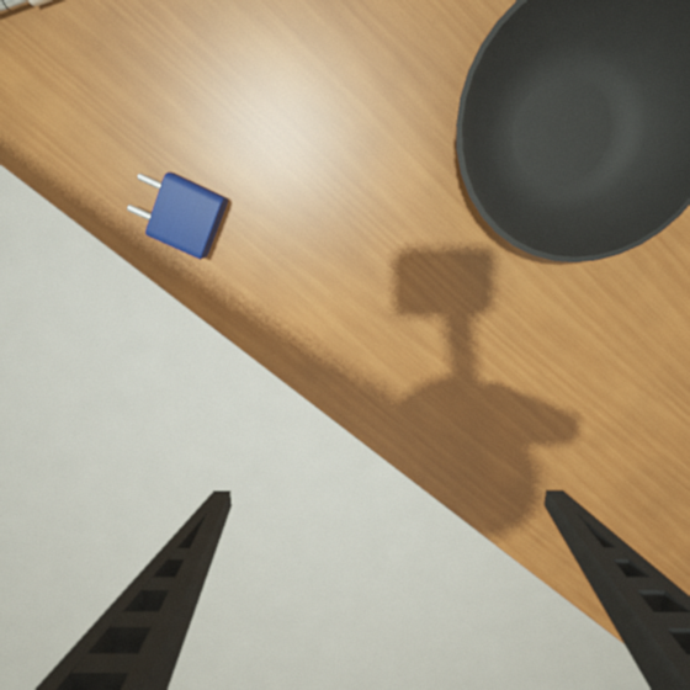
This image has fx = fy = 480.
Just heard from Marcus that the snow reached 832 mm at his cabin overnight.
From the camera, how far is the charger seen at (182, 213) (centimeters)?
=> 27.3 centimetres
